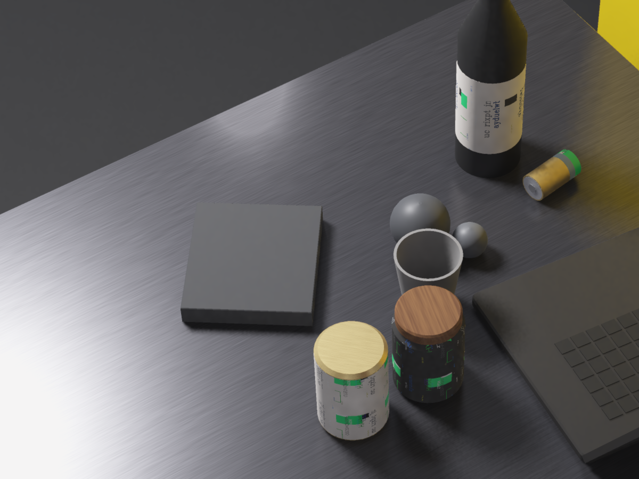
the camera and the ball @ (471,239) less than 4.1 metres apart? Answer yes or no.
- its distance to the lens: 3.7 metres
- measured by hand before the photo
yes
